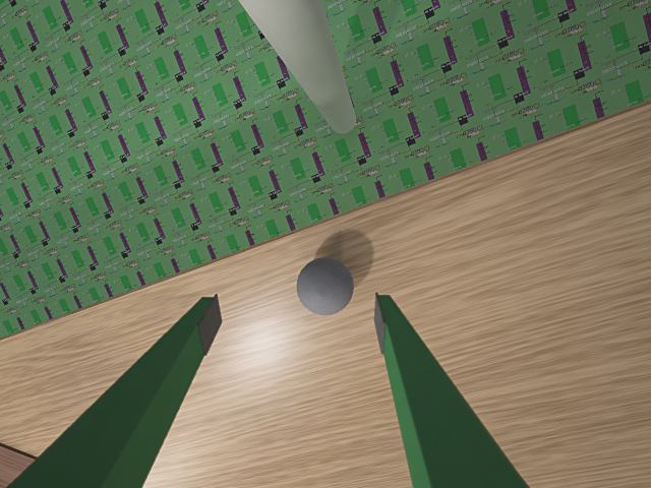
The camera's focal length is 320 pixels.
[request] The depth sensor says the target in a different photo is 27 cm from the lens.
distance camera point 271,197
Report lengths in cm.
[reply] roughly 115.1 cm
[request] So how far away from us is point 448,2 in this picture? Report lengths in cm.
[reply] roughly 96.2 cm
